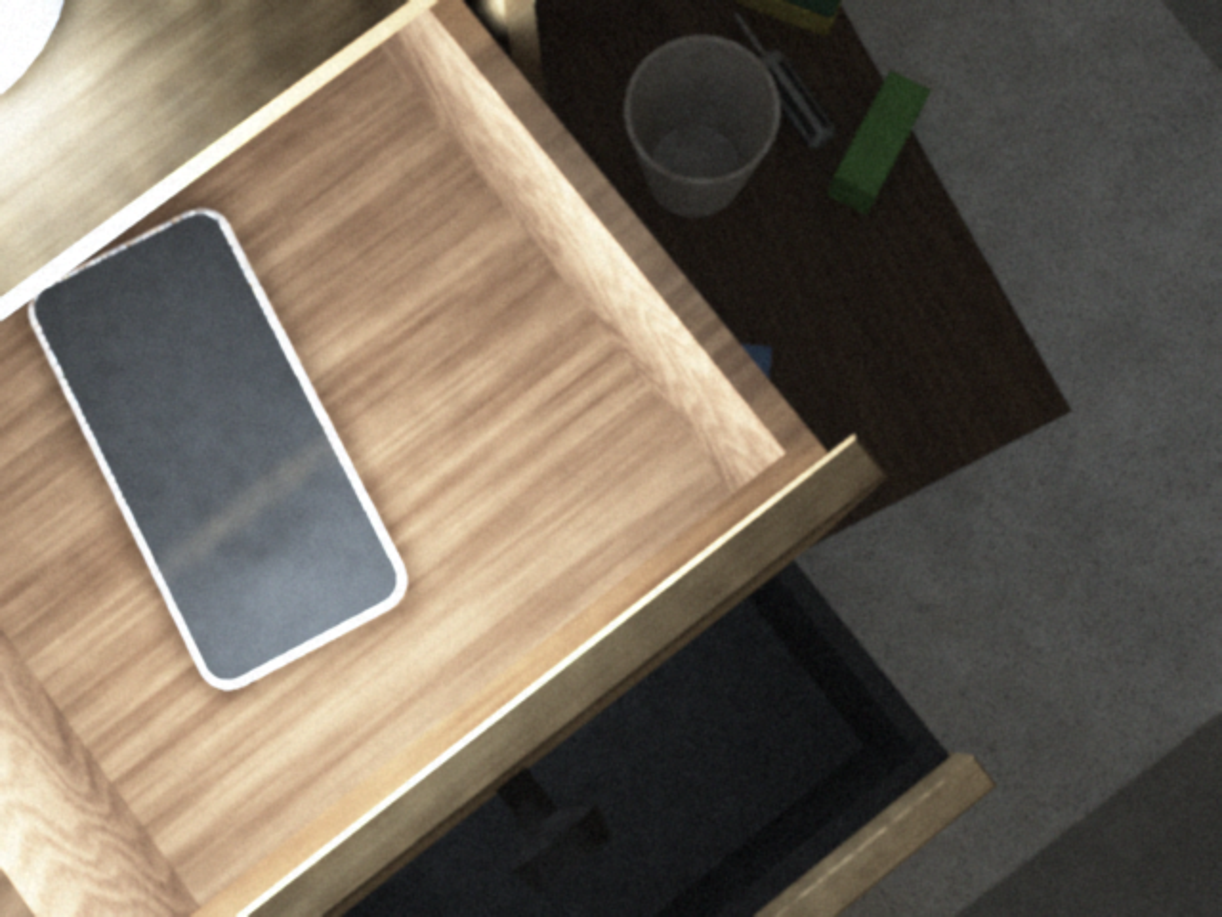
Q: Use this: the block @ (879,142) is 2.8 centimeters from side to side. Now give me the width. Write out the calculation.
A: Physical size = 2.8 cm (given)
No estimate is needed, so the answer is 2.8 cm.
